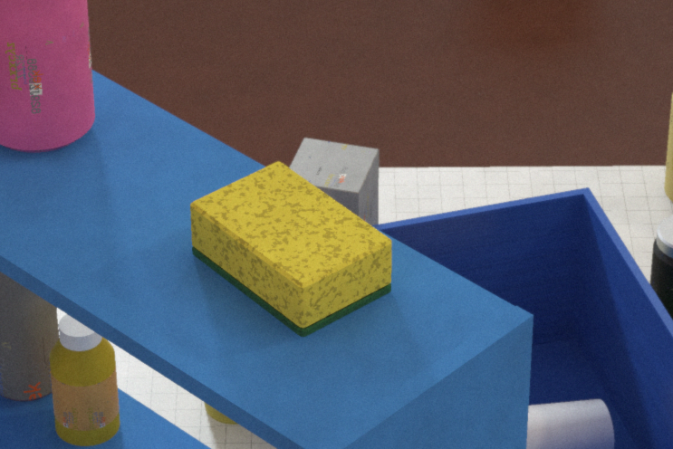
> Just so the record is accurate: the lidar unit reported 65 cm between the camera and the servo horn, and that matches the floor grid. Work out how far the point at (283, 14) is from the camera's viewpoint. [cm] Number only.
433
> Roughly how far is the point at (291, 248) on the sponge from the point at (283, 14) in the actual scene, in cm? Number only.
280
